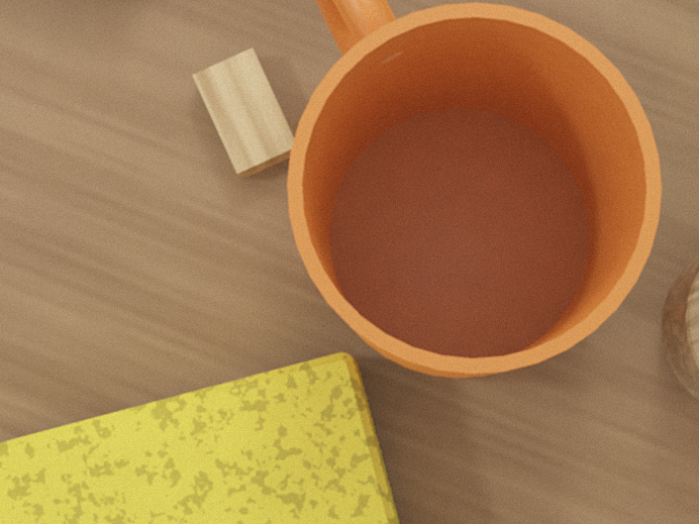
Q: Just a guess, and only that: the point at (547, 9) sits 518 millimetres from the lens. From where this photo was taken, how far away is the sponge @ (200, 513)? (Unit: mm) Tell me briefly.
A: Roughly 373 millimeters from the viewpoint.
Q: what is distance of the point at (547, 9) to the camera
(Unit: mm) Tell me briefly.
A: Approximately 413 millimeters.
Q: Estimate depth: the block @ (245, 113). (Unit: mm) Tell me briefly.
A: That's 403 millimeters.
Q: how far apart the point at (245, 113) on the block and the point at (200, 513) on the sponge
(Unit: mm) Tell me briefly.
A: I get 106 millimeters.
